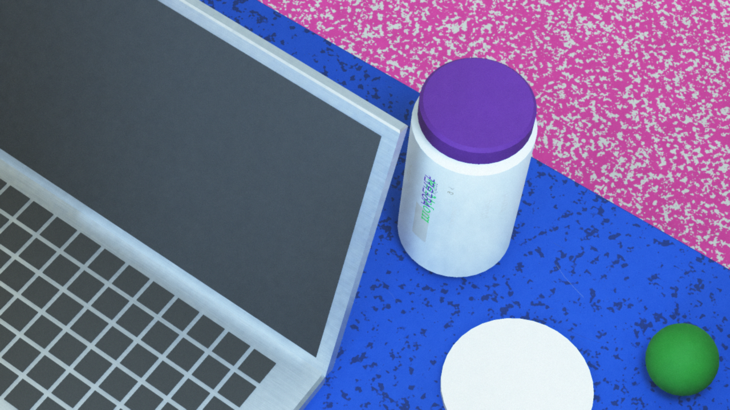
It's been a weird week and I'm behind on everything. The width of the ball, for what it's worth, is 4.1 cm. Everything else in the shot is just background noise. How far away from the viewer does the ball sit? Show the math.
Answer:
Actual size ≈ 4.1 cm (as stated)
Opposite edges: (645, 359), (718, 359)
Size in the image = 718 − 645 = 73 px
Focal length ≈ 1580 px
Depth = focal length × actual size / size in the image = 1580 × 4.1 / 73 = 88.7 cm
